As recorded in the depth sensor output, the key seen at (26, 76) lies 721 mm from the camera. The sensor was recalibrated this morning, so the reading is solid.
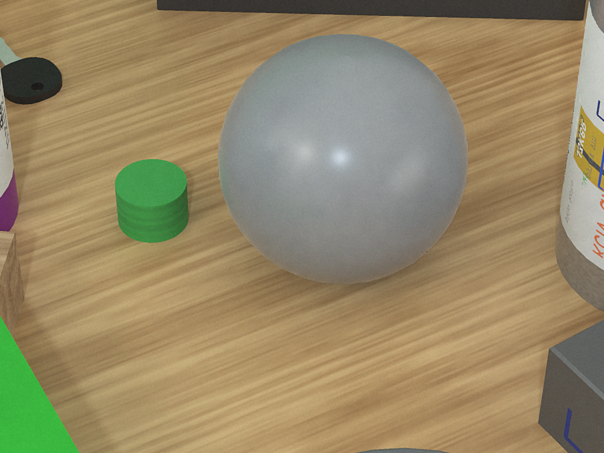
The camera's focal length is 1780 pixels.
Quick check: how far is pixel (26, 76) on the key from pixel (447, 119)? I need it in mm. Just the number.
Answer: 203
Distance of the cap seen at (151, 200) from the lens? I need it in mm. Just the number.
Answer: 645
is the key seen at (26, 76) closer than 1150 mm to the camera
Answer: yep
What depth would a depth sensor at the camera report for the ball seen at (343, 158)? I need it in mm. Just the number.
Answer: 580
